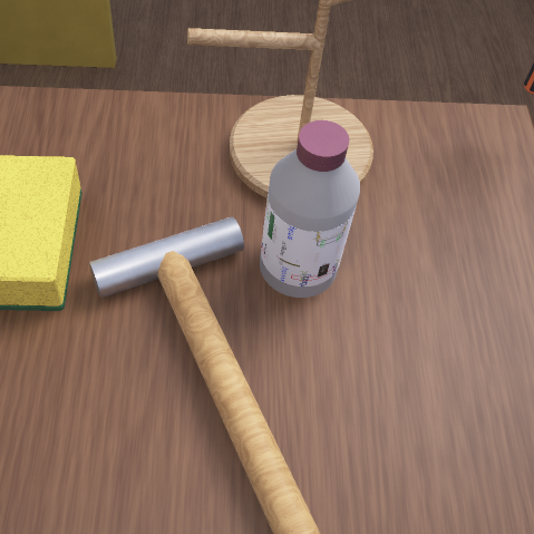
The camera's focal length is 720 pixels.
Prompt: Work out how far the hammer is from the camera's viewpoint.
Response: Around 448 mm.

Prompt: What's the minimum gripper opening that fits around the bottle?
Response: It measures about 54 mm.

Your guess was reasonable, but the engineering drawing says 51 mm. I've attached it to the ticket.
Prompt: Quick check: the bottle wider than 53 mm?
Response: No.

